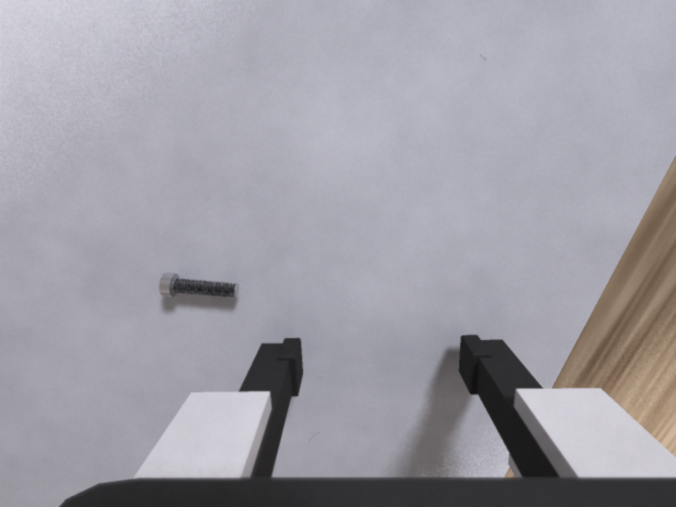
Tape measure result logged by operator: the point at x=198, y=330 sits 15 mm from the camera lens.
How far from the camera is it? That 15 mm doesn't fit this picture. I'd estimate 15.4 cm.
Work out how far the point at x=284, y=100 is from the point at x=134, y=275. Around 9.1 cm.
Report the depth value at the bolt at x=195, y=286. Depth: 14.1 cm.
